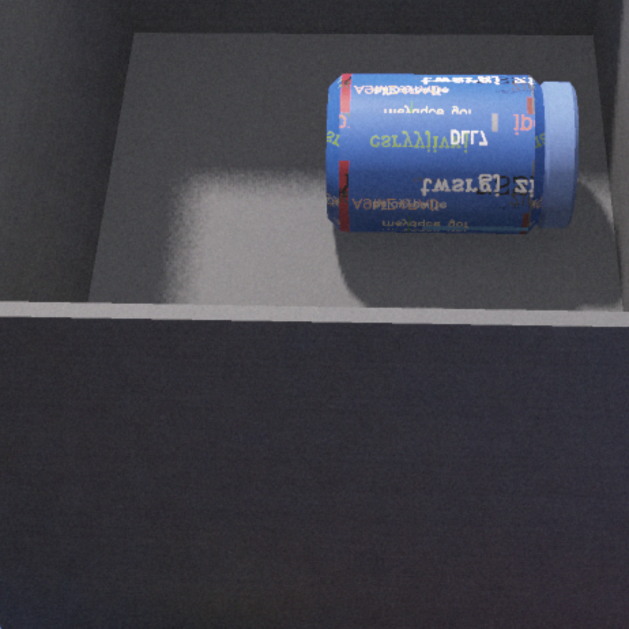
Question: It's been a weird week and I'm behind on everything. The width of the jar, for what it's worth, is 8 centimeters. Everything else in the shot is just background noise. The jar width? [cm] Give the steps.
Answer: Physical span ≈ 8.0 cm, as given
There's nothing to calculate: the width is 8.0 cm.
